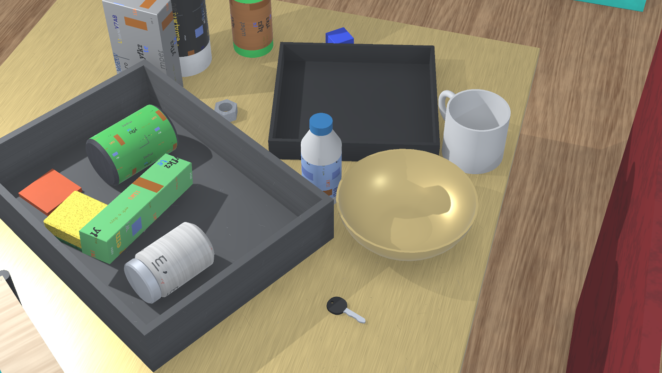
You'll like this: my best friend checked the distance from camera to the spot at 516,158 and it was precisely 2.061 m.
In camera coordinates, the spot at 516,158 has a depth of 2.061 m.
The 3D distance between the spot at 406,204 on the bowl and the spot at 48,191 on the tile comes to 0.438 m.
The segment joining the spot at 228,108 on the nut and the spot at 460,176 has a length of 0.34 m.
